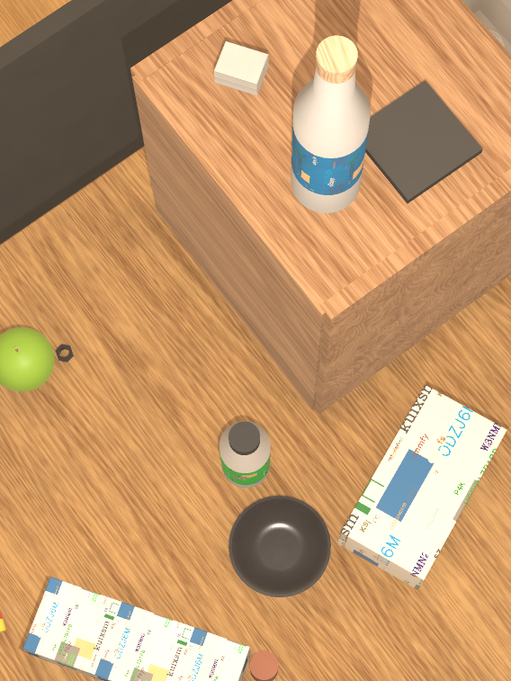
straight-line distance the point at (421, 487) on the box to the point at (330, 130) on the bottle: 0.457 meters
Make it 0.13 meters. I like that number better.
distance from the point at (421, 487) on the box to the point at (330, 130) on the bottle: 0.457 meters
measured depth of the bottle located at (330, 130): 1.186 meters
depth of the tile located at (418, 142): 1.34 meters
